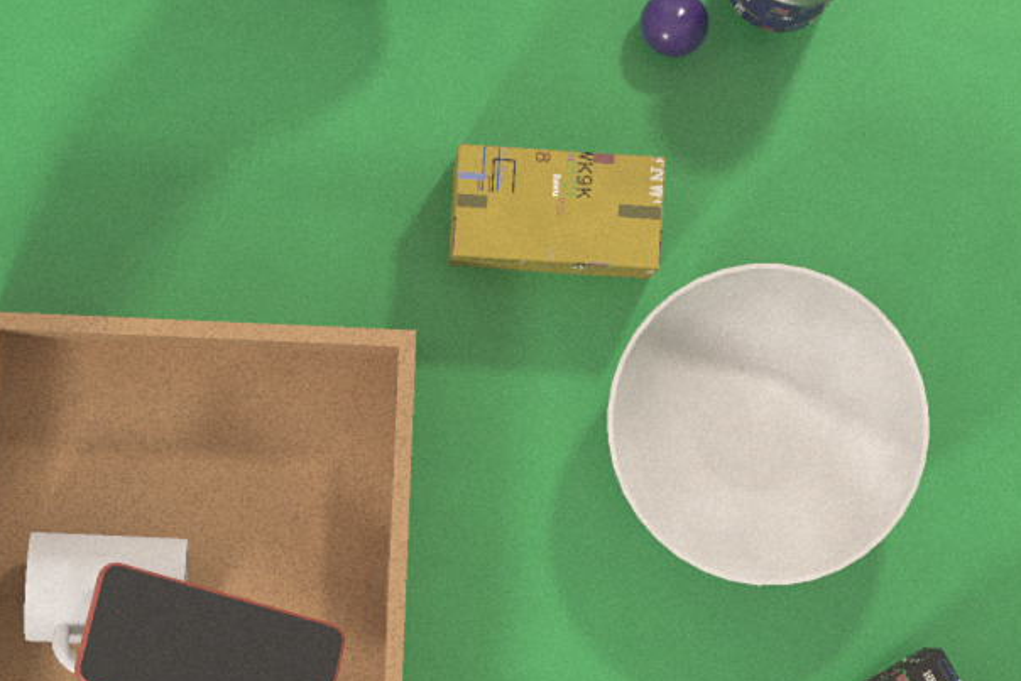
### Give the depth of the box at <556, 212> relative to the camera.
251 cm.

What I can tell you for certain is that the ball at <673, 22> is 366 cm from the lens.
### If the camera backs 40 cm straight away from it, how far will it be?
406 cm.

